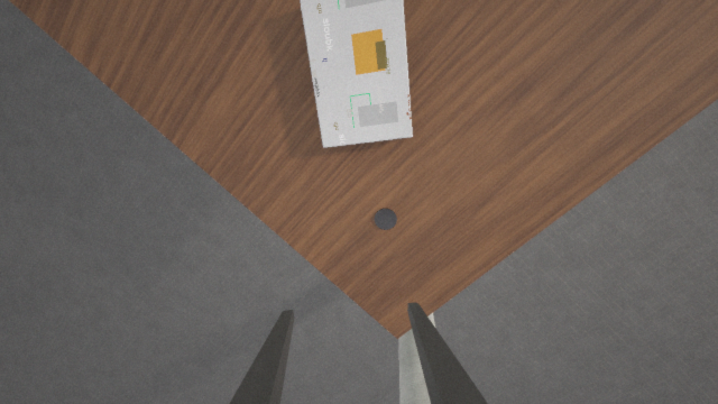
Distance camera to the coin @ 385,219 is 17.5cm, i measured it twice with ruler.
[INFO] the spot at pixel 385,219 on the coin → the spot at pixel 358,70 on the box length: 8.9cm
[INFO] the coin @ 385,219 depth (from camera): 17.5cm
